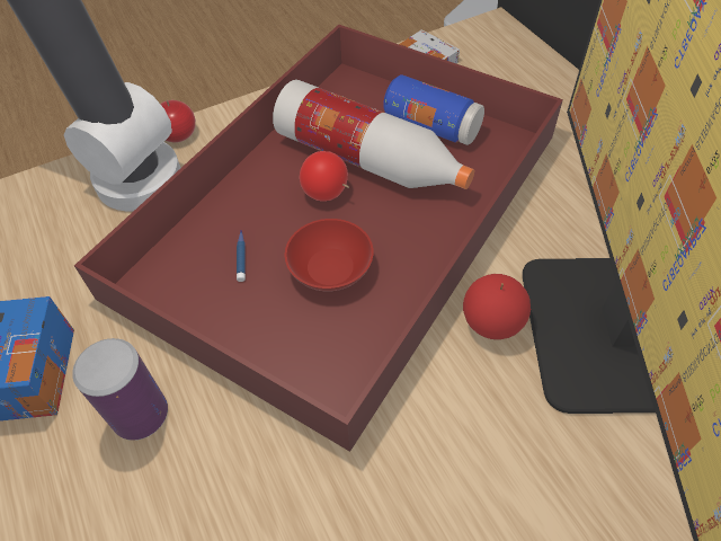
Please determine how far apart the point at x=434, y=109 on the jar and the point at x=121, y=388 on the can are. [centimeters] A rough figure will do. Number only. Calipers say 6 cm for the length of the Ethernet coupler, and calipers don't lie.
60

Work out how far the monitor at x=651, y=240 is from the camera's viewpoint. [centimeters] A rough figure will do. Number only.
63

